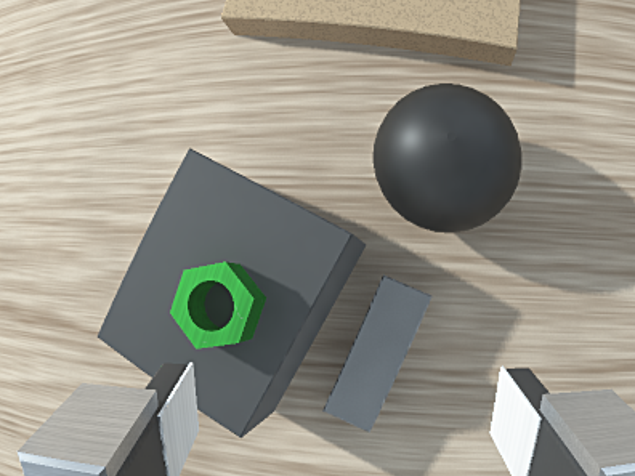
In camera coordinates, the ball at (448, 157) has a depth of 18.9 cm.
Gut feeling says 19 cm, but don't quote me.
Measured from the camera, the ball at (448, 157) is 18.9 cm away.
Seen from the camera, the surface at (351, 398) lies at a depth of 23.6 cm.
